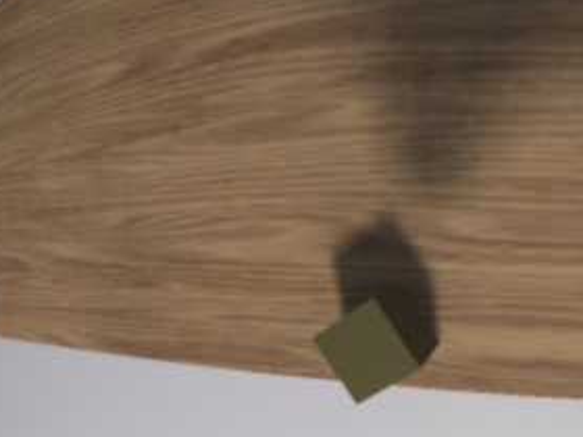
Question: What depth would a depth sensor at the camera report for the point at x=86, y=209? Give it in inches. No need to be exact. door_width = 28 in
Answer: 10 in

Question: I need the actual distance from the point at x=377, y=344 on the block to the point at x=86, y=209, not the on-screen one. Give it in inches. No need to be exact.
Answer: 6 in

